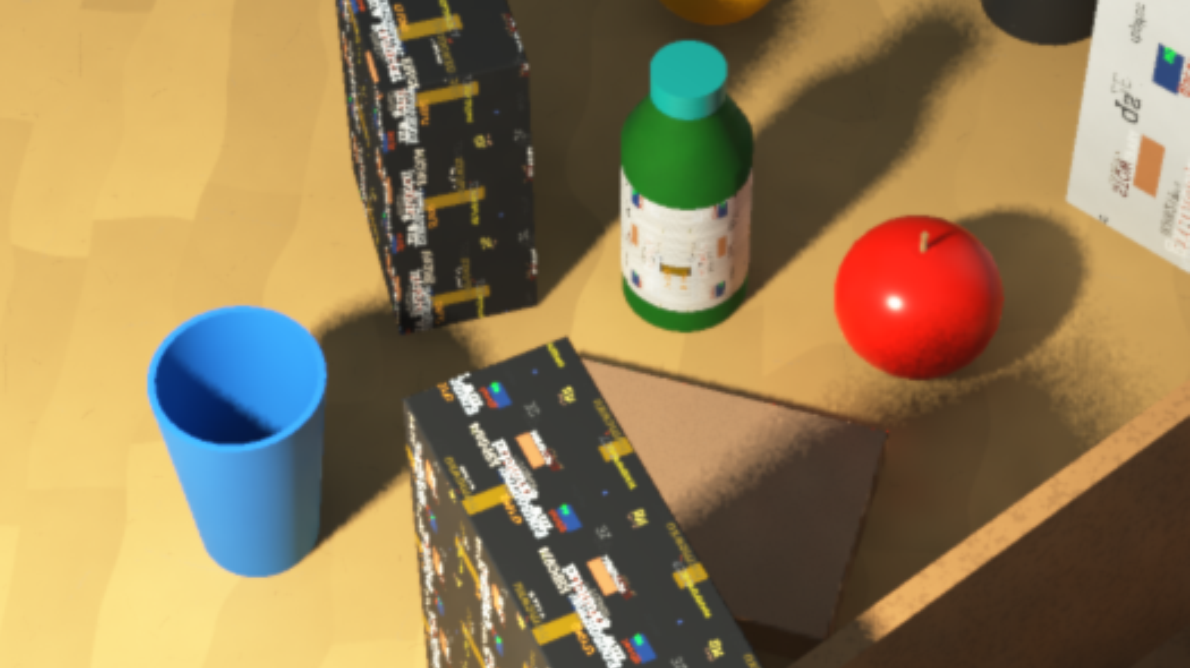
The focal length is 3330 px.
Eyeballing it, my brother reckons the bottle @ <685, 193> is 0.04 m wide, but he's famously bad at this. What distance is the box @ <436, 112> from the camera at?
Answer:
1.3 m
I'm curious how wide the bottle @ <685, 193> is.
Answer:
0.05 m
